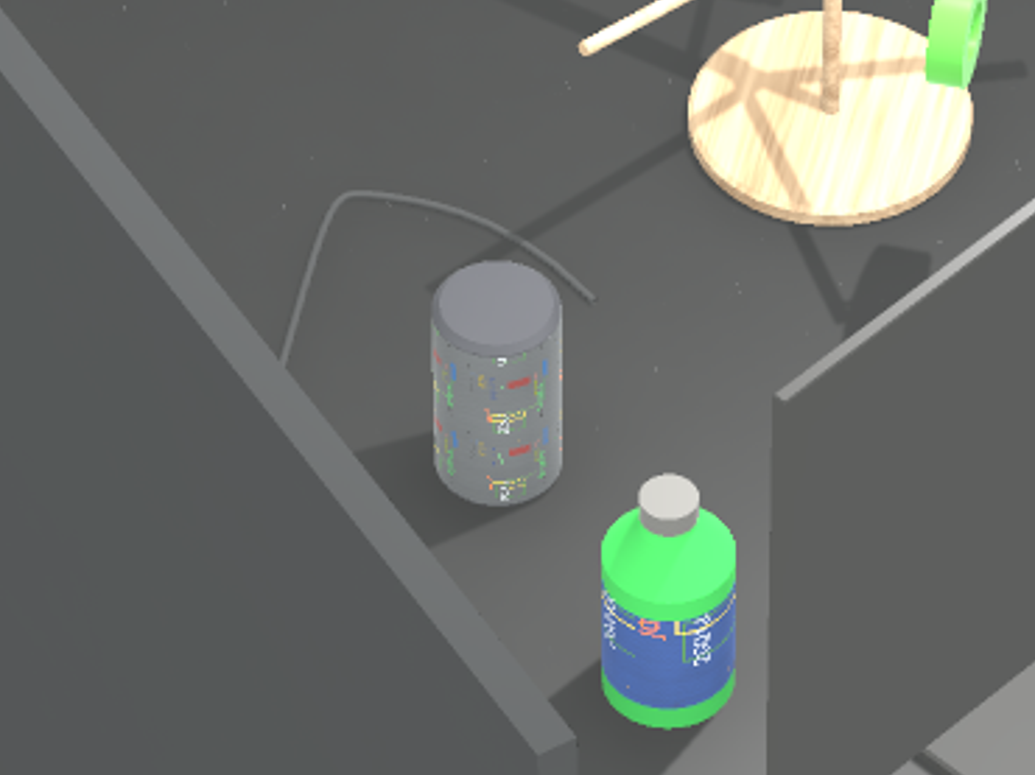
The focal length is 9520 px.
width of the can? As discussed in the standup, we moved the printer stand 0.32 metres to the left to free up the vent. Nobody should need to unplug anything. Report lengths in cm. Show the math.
Distance ~ 484.0 cm
Edges: (434, 383), (560, 383)
Apparent size = 560 - 434 = 126 px
Physical size = distance * apparent size / focal length = 484.0 * 126 / 9520 = 6.4 cm
